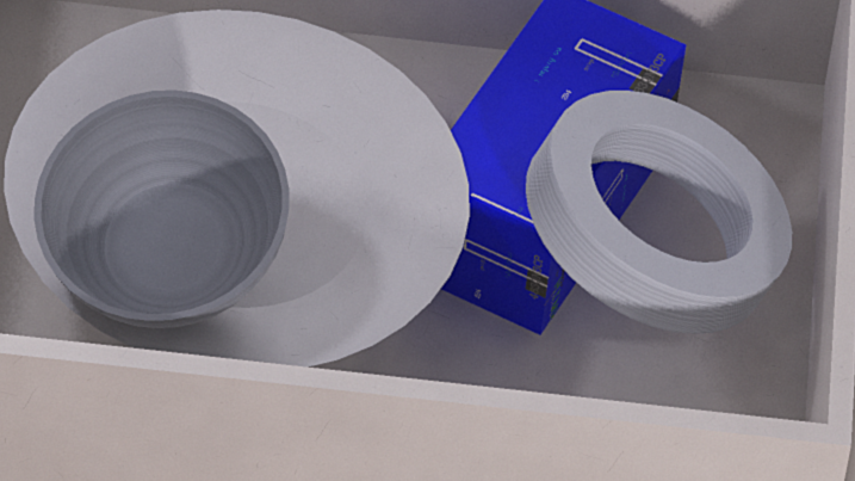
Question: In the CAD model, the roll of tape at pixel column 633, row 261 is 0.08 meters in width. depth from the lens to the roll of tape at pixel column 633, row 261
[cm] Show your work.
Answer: Actual span: about 8.0 cm (given)
Edge pixels: (546, 137), (771, 287)
Span in pixels = sqrt((771 - 546)^2 + (287 - 137)^2) = 270 px
Focal length: about 6480 px
Depth = focal length * actual span / span in pixels = 6480 * 8.0 / 270 = 192.0 cm
